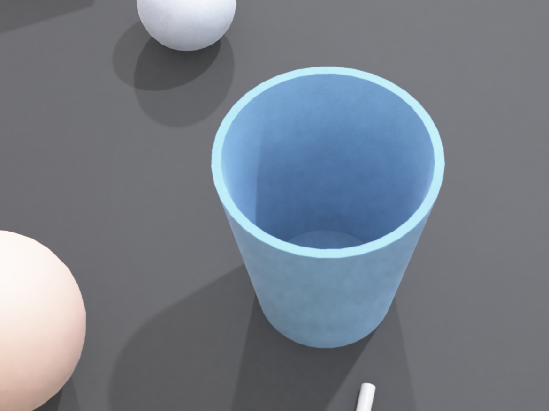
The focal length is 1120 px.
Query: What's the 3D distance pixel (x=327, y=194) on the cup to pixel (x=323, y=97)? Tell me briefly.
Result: Approximately 5.1cm.
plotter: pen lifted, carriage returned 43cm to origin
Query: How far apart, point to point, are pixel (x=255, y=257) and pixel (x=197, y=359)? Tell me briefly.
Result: Around 7.2cm.
